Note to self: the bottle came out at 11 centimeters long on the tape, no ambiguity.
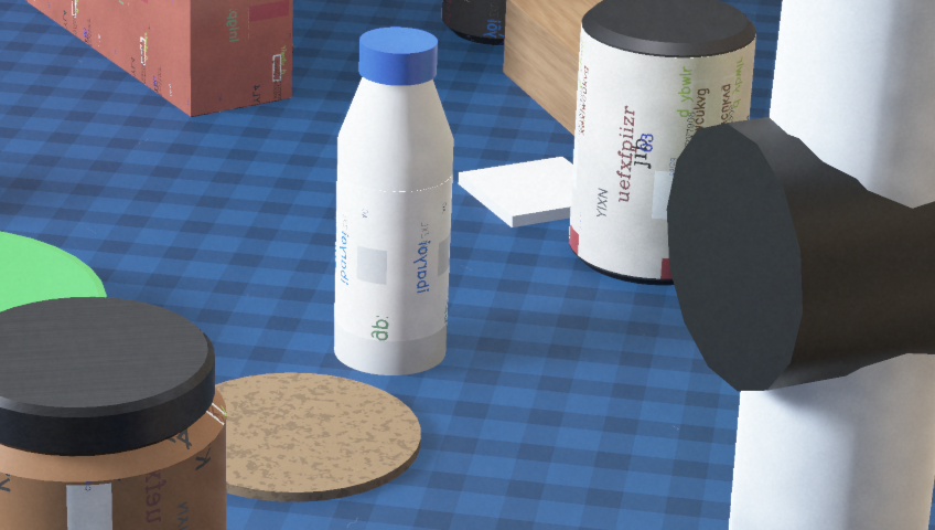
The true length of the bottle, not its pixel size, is 11 centimeters.
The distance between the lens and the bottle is 84 centimeters.
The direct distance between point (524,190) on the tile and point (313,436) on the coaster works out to 20 centimeters.
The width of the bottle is 4 centimeters.
